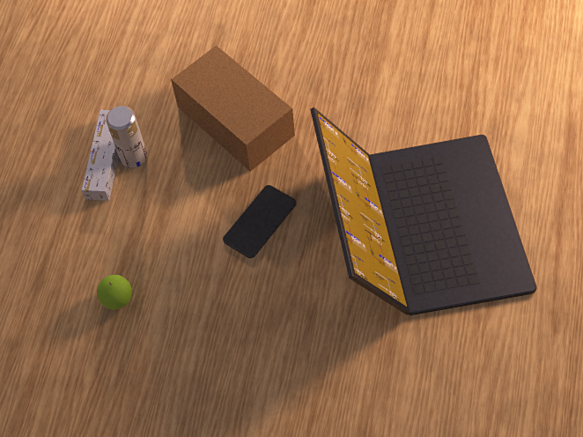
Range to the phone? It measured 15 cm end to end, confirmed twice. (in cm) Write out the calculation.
Actual size = 15.0 cm (as stated)
Opposite edges: (236, 250), (282, 192)
Apparent size = √((282 − 236)² + (250 − 192)²) = 74 px
Focal length ≈ 1020 px
Distance from the camera = focal length × actual size / apparent size = 1020 × 15.0 / 74 = 206.8 cm
